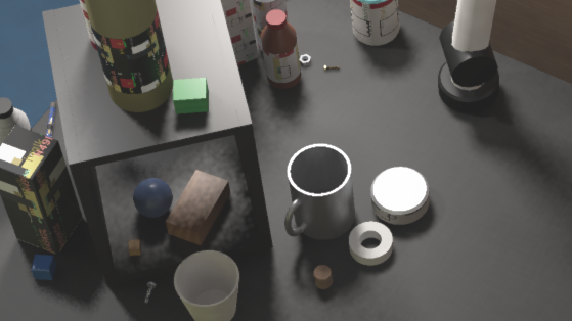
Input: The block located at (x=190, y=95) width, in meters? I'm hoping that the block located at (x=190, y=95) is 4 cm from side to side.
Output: 0.05 metres
